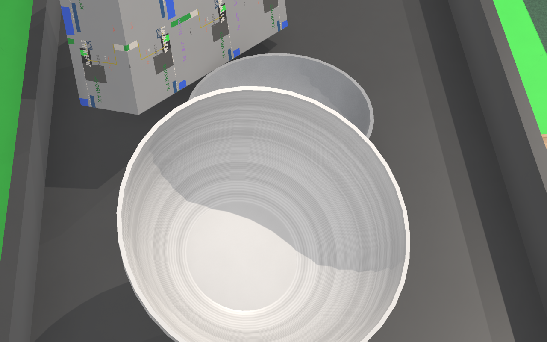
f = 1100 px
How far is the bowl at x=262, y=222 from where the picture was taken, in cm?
80.1 cm
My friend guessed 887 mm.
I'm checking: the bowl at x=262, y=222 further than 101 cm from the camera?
nope
